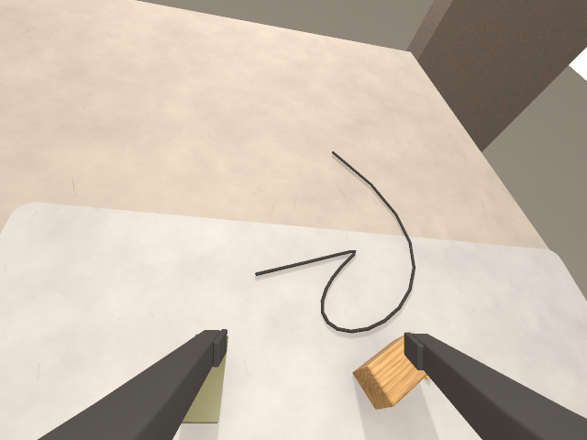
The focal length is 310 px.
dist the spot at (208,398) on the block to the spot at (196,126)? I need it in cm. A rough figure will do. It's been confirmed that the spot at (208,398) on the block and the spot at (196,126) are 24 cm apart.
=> 24 cm.
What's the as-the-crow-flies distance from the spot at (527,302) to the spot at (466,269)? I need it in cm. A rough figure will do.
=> About 6 cm.
